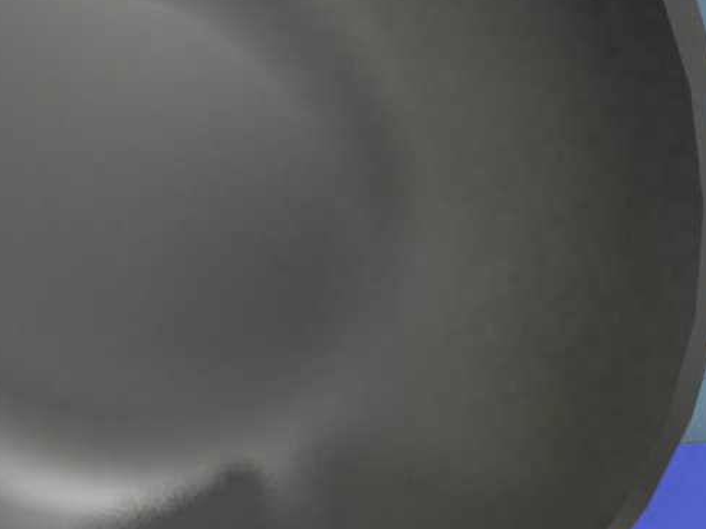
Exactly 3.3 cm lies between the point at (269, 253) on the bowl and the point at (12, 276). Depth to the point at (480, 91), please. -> About 8.4 cm.
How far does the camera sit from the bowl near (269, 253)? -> About 10.1 cm.
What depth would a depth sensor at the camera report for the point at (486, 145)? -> About 8.7 cm.
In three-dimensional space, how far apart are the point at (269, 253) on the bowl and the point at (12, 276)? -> 3.3 cm.
